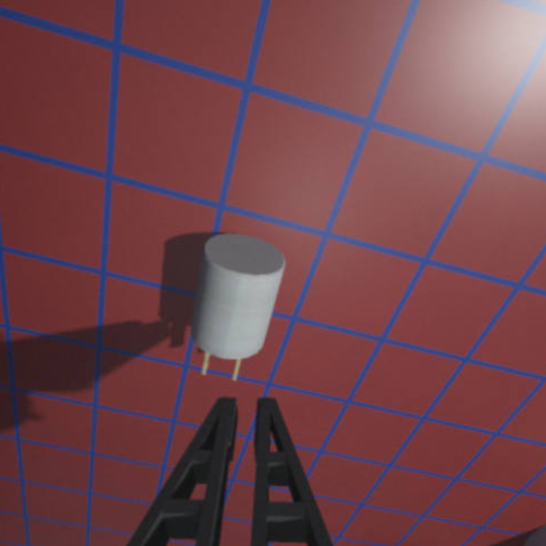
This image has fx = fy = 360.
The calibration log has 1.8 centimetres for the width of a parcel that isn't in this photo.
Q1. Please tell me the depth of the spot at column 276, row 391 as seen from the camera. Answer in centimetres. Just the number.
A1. 18.6

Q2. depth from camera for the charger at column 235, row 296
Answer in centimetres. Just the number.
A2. 12

